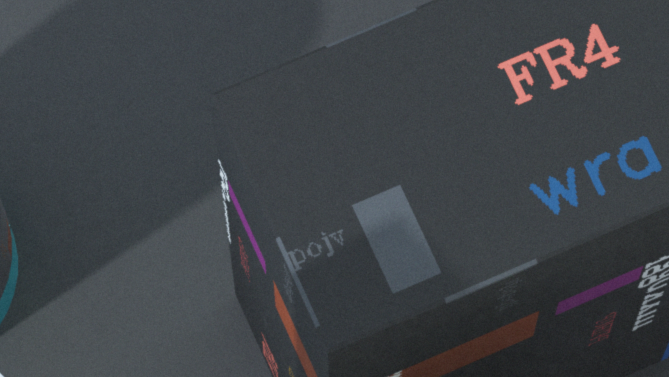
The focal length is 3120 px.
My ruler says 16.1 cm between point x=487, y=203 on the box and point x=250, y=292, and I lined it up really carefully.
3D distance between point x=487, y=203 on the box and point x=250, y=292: 16.1 cm
